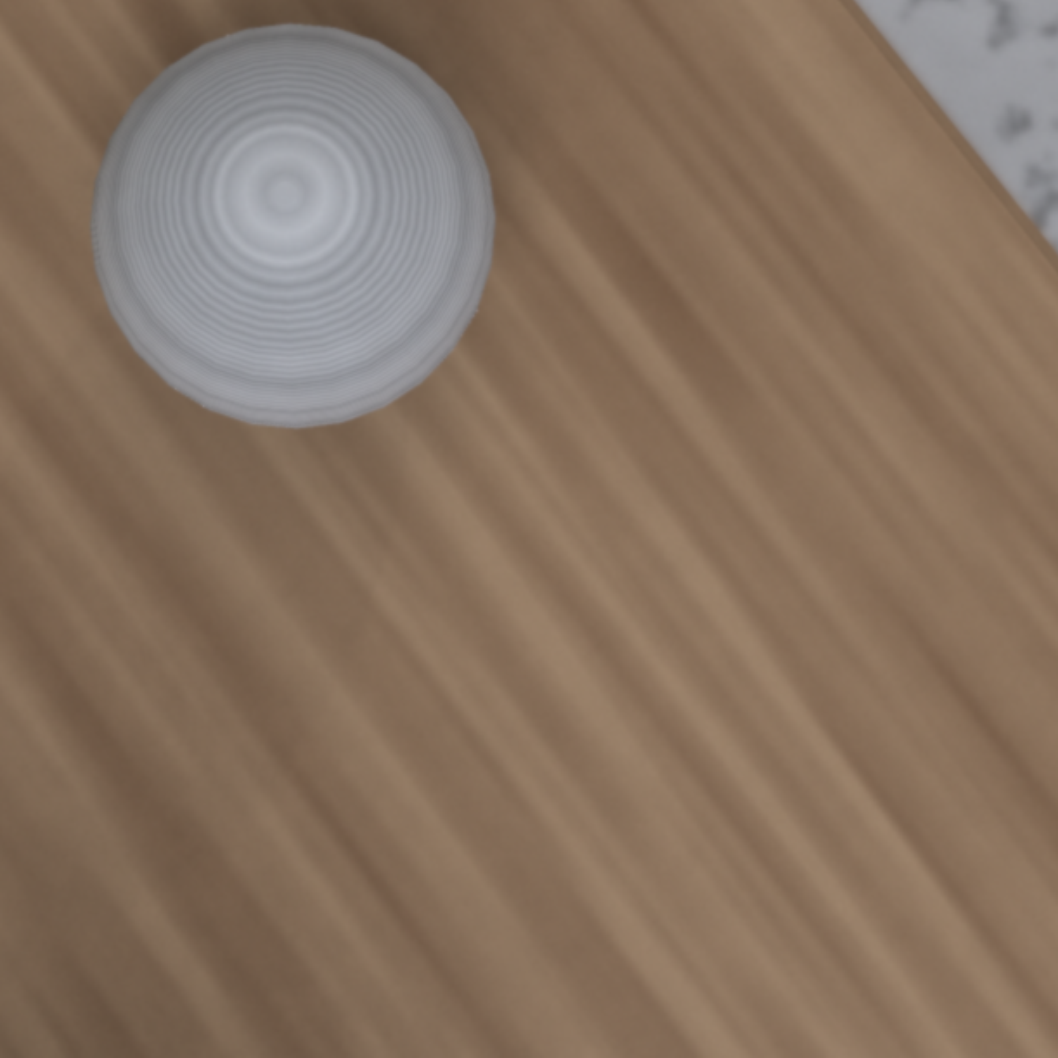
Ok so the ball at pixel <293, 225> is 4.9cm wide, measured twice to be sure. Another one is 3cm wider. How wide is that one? That comes to 7.9cm.
